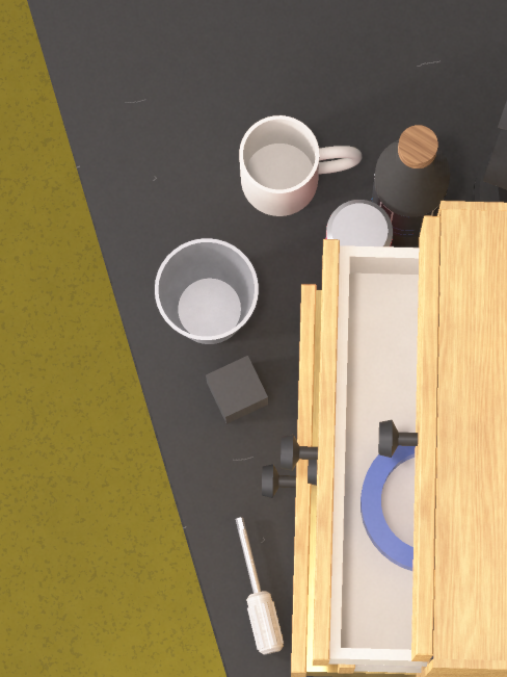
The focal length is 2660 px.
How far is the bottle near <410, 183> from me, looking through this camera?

2.08 m

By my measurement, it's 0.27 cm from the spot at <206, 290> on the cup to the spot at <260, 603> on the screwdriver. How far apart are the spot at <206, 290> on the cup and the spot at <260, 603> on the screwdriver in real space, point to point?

Roughly 0.27 m. The 0.27 cm figure must have the wrong number or unit.

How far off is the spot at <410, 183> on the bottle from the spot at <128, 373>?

0.94 m

